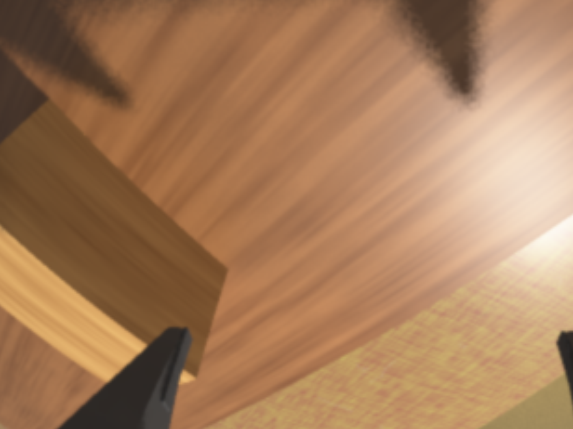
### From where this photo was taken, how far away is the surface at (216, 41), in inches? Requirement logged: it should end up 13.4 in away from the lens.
~5.4 in

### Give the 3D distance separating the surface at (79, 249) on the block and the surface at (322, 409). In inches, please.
~7.2 in

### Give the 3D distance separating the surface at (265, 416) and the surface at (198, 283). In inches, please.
~5.8 in

